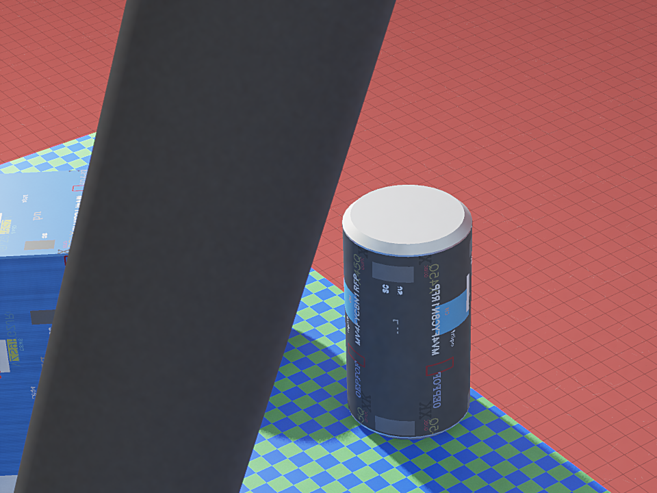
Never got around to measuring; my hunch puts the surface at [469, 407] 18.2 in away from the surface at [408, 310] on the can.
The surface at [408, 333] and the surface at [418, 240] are 2 in apart.
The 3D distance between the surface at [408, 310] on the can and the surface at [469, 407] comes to 3.8 in.
